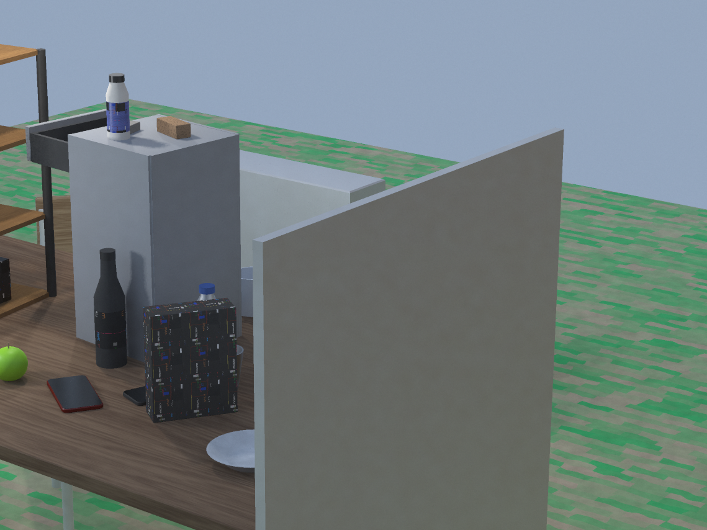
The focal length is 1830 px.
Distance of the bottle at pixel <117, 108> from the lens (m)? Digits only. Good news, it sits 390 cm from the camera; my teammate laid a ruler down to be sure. 3.9
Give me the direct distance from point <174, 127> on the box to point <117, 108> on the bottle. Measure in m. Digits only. 0.13
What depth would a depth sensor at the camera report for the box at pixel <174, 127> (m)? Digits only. 3.93
